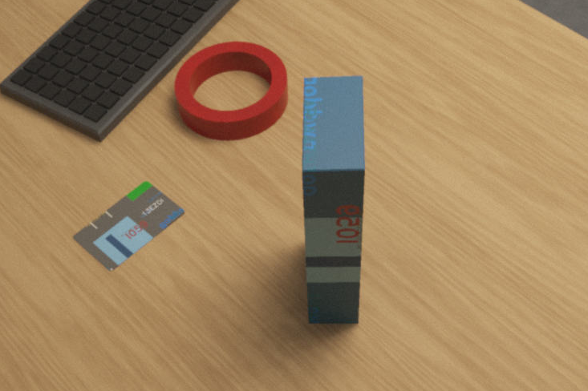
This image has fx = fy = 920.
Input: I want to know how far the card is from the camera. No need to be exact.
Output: 0.79 m.
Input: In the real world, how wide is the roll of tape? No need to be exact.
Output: 0.1 m.
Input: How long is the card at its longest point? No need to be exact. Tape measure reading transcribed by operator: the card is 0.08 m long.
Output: 0.08 m.
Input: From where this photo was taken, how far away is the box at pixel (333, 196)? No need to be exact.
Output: 0.55 m.
